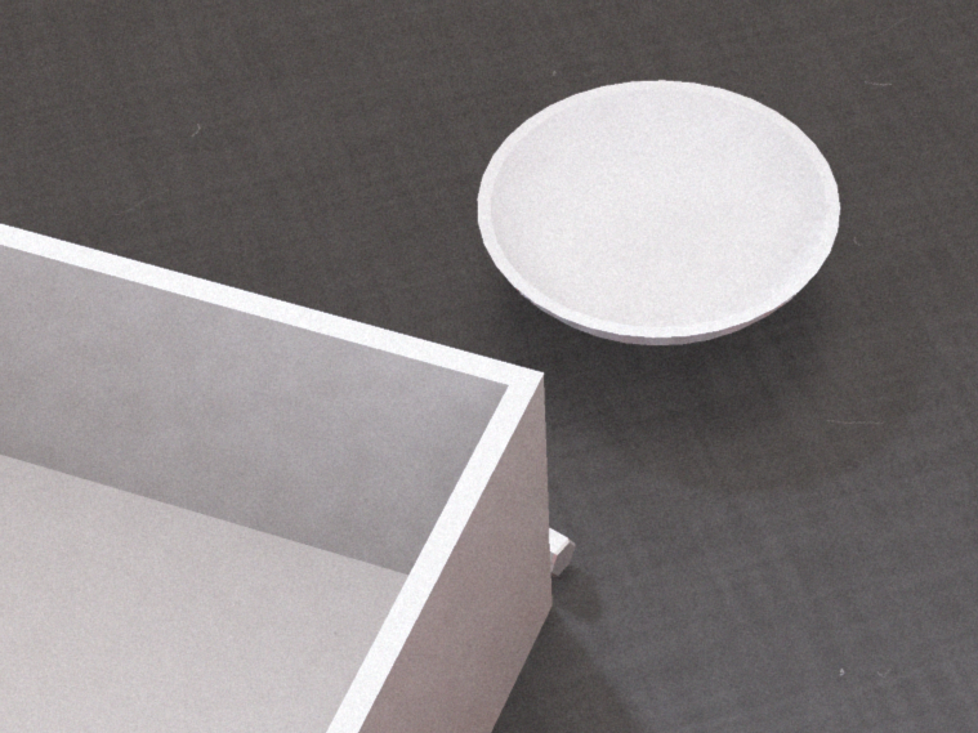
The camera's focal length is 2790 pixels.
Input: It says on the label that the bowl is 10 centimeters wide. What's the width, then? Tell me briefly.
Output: 10 centimeters wide.
